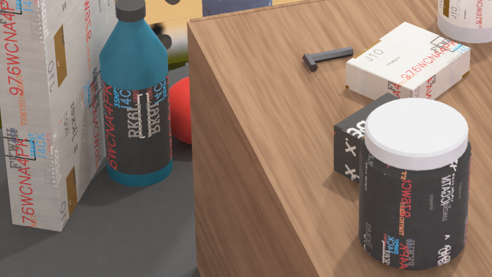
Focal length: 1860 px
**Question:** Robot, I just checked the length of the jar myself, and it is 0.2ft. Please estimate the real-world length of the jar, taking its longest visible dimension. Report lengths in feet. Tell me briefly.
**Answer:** The overall length of the jar works out to 0.2ft.

